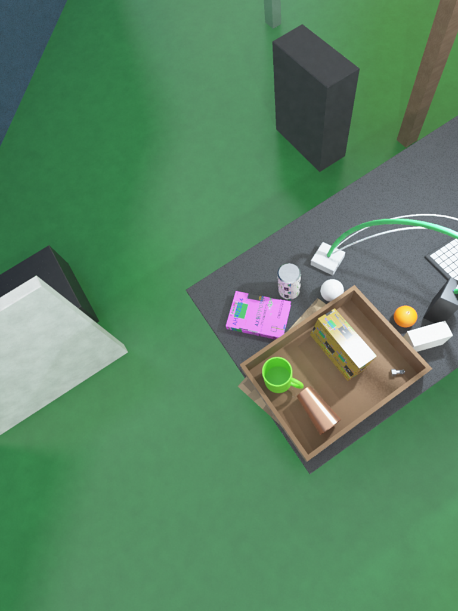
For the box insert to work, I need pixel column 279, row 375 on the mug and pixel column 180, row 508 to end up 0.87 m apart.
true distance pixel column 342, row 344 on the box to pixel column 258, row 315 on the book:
0.27 m
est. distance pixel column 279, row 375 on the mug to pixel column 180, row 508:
1.119 m
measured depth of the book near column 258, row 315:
1.222 m
